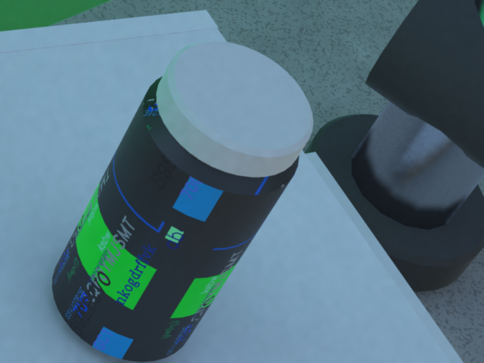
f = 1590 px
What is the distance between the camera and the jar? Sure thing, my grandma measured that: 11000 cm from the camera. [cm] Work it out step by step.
11000 cm can't be right, so I'll go by the picture.
True span ≈ 6.2 cm
Endpoints: (109, 164), (252, 239)
Span in pixels = sqrt((252 - 109)^2 + (239 - 164)^2) = 161 px
Depth = focal length * true span / span in pixels = 1590 * 6.2 / 161 = 61.2 cm
